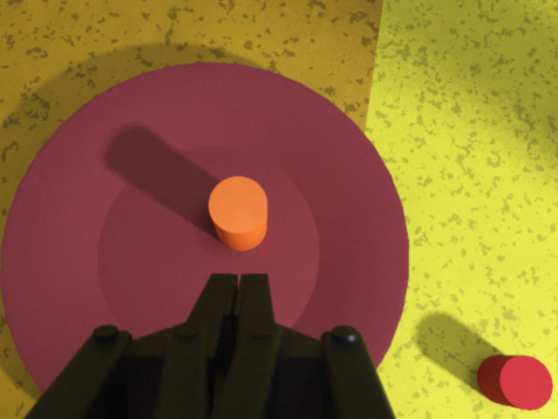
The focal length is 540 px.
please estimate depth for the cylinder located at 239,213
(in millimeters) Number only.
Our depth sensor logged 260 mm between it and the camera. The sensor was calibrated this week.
260
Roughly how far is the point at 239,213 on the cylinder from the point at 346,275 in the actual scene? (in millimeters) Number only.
74
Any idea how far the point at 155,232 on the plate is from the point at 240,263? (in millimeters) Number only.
52
